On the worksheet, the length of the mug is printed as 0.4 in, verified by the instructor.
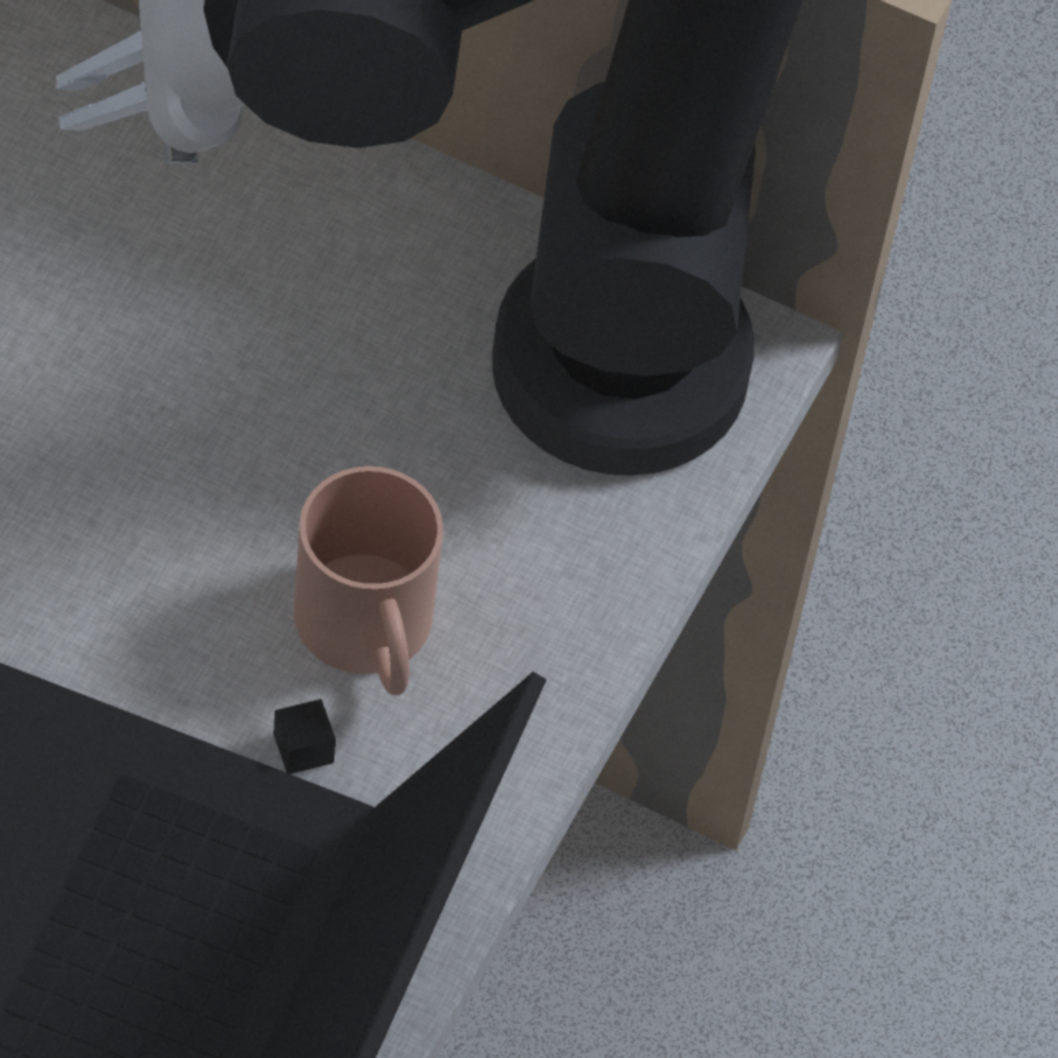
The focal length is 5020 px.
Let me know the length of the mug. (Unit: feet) It looks closer to 0.4 ft, so I'd double-check that 0.4 in.
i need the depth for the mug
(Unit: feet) About 8.9 ft
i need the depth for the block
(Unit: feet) About 8.6 ft
